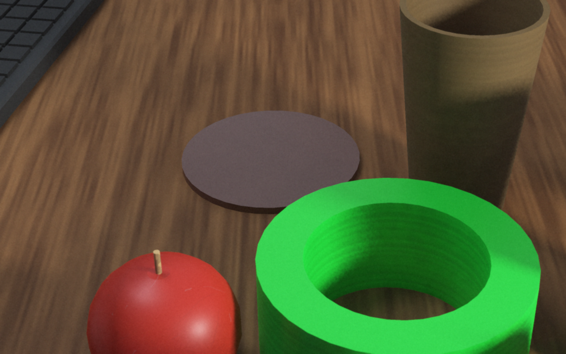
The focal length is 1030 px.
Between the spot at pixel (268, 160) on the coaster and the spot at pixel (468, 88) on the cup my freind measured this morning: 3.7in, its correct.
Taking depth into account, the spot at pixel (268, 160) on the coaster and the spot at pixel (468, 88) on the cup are 3.7in apart.
